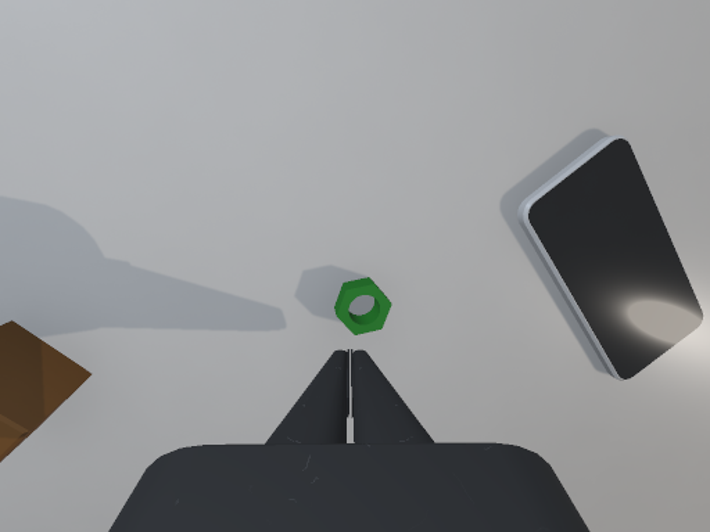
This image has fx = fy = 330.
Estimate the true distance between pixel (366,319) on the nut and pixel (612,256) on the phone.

roughly 14.8 centimetres

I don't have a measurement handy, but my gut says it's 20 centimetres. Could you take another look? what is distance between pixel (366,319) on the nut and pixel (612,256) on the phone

roughly 14.8 centimetres

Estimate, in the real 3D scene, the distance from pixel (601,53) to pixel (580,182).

roughly 6.6 centimetres

